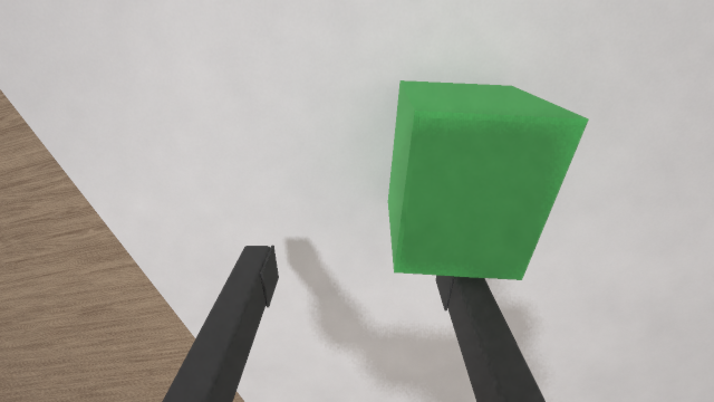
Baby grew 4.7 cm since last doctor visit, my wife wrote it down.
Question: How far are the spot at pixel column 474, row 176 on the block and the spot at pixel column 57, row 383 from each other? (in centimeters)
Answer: 233 cm.

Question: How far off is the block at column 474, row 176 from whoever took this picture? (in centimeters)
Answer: 8.1 cm.

